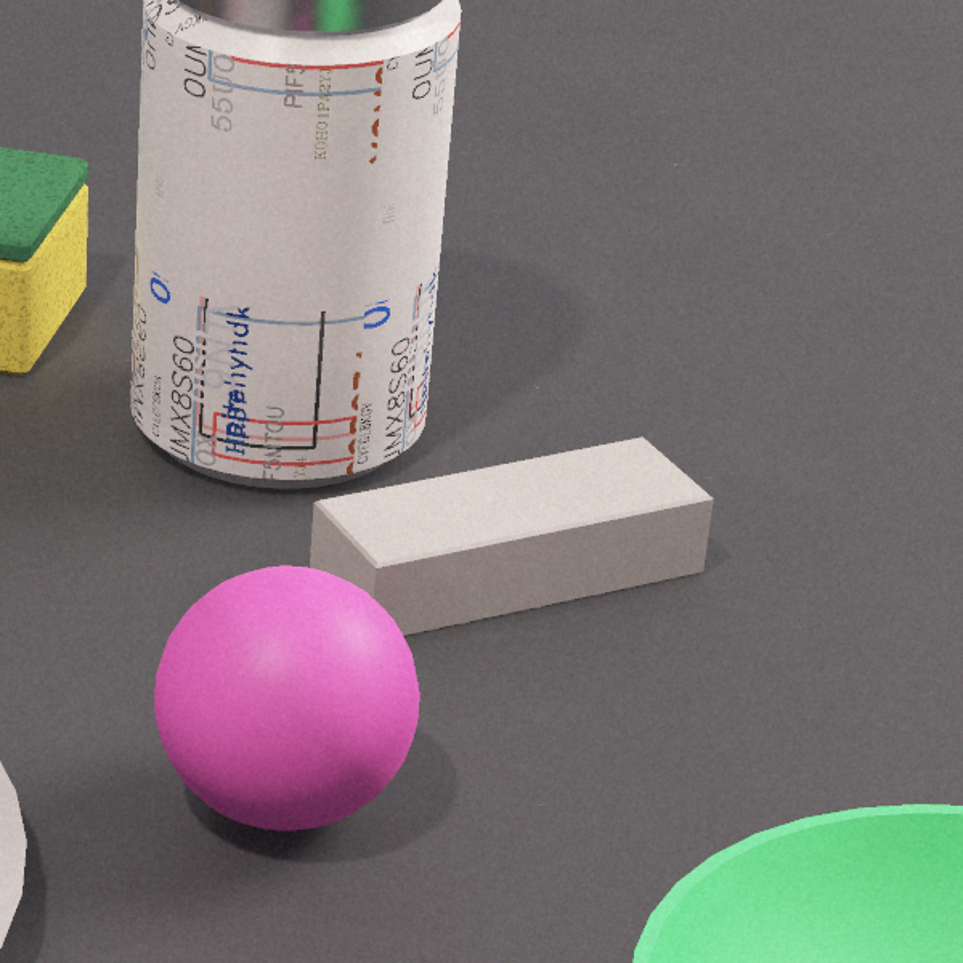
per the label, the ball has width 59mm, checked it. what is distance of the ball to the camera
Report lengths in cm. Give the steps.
Real size = 5.9 cm (from the question)
Endpoints: (162, 657), (412, 740)
Size in the image = √((412 − 162)² + (740 − 657)²) = 263 px
Focal length ≈ 3310 px
Distance from the camera = focal length × real size / size in the image = 3310 × 5.9 / 263 = 74.3 cm
